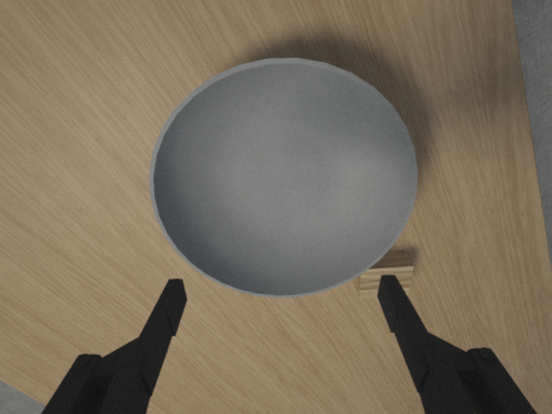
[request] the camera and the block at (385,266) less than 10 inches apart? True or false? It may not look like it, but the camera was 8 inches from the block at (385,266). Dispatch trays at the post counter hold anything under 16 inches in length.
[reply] True.
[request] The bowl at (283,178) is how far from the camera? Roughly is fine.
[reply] Around 7 inches.
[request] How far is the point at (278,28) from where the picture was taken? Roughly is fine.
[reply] Around 6 inches.
